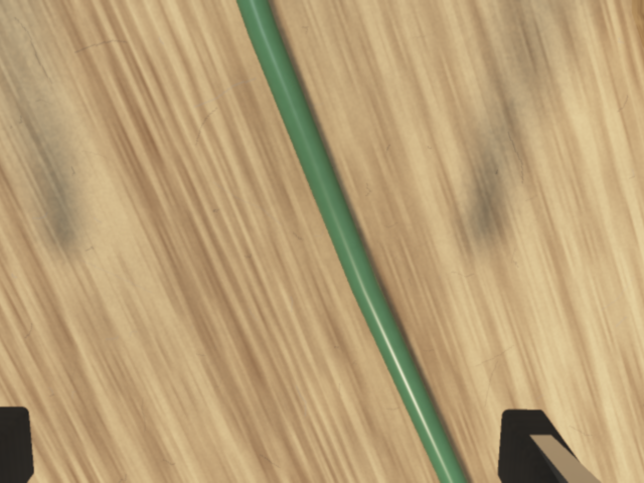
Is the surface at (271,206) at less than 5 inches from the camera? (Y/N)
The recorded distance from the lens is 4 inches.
Y

